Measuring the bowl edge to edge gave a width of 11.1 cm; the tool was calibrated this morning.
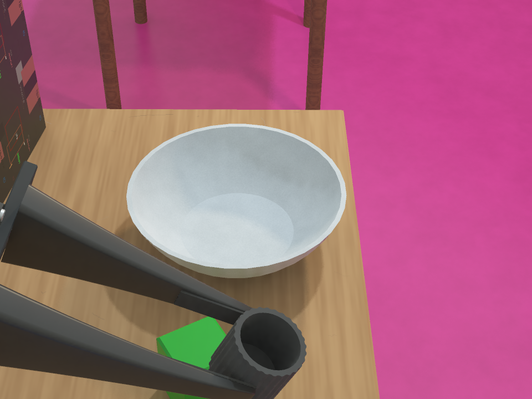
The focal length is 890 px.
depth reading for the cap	31.8 cm
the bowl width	11.1 cm
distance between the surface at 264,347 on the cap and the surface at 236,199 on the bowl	18.7 cm
